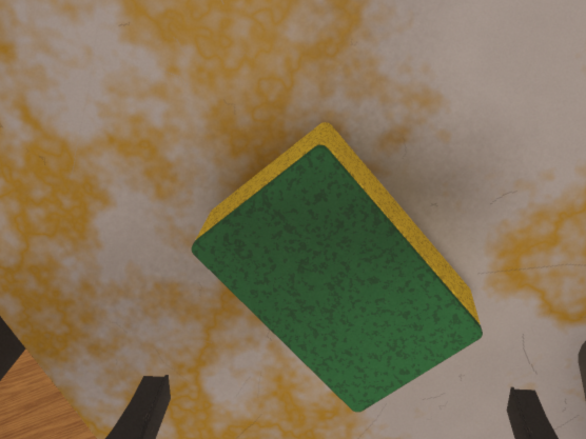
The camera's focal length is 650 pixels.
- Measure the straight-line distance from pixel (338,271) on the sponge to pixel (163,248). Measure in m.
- 0.09 m
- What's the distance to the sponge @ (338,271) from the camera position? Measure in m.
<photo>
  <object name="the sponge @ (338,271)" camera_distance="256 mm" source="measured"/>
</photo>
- 0.256 m
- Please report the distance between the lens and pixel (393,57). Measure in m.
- 0.254 m
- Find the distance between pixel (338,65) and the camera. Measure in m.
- 0.258 m
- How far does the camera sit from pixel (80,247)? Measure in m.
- 0.306 m
